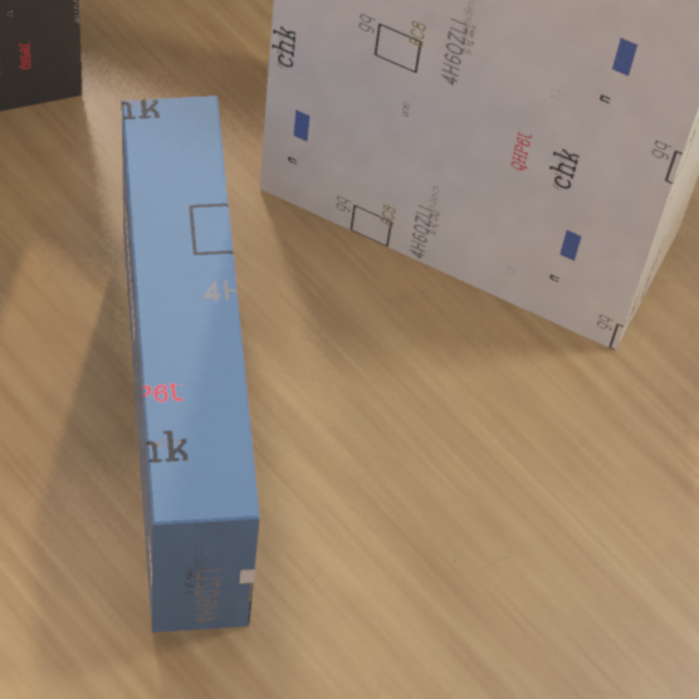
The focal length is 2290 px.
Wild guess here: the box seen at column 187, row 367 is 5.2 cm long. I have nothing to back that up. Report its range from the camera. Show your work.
Physical size ≈ 19.3 cm
Edges: (171, 98), (209, 627)
Size in pixels = √((209 - 171)² + (627 - 98)²) = 530 px
Distance = focal length × physical size / size in pixels = 2290 × 19.3 / 530 = 83.4 cm
